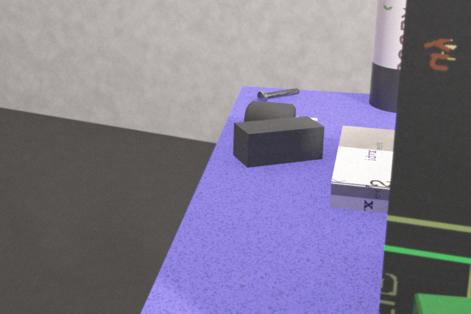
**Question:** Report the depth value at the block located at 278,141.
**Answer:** 545 millimetres

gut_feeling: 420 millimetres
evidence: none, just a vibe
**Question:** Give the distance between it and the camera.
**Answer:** 545 millimetres

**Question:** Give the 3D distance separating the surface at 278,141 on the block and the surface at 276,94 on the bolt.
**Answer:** 166 millimetres

